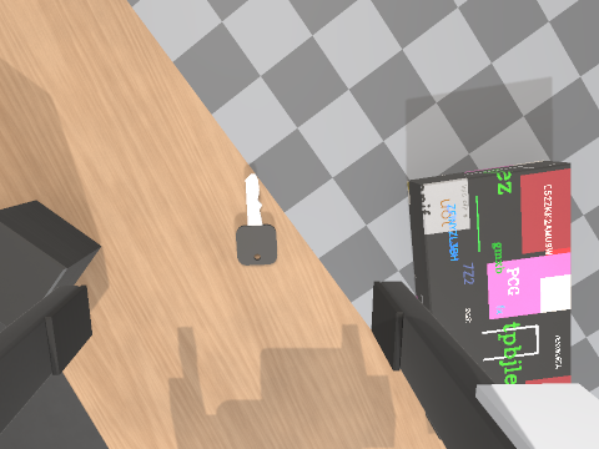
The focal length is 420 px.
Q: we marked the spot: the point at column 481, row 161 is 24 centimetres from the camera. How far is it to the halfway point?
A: 12 centimetres
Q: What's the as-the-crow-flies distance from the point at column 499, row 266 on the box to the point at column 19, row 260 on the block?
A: Roughly 24 centimetres
